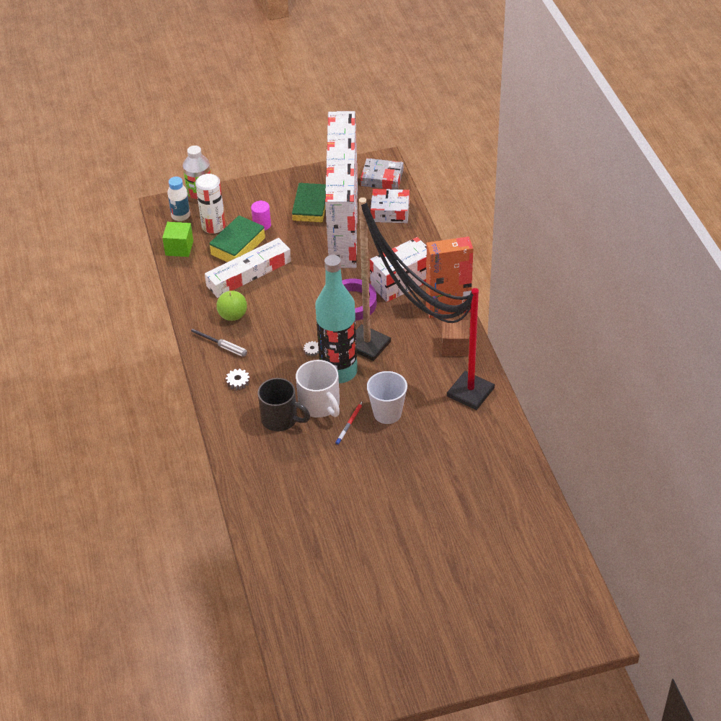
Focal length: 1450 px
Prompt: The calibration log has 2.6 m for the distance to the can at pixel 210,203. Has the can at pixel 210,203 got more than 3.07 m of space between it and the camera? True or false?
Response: false

